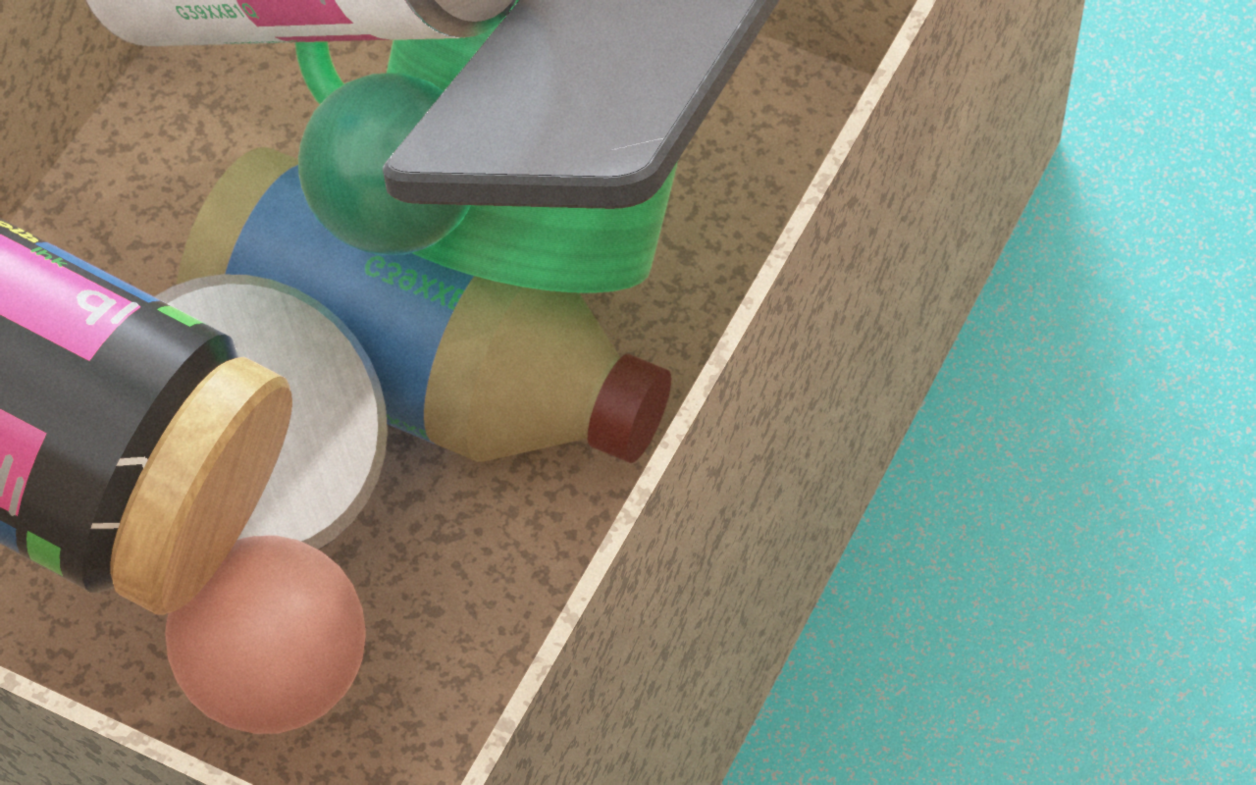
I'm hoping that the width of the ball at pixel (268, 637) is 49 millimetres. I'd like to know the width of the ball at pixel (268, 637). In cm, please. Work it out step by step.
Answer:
Distance ≈ 74.1 cm
Endpoints: (202, 712), (338, 566)
Size in pixels = sqrt((338 - 202)^2 + (712 - 566)^2) = 200 px
Focal length ≈ 2770 px
True size = distance * size in pixels / focal length = 74.1 * 200 / 2770 = 5.4 cm
